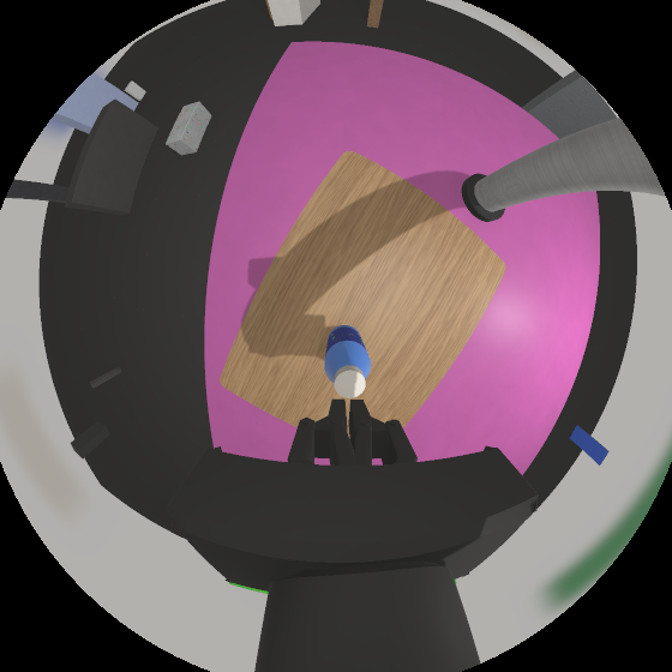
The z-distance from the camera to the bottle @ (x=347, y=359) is 22.8 centimetres.
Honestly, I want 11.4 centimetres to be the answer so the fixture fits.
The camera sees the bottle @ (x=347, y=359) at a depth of 22.8 centimetres.
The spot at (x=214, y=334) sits 35.2 centimetres from the camera.
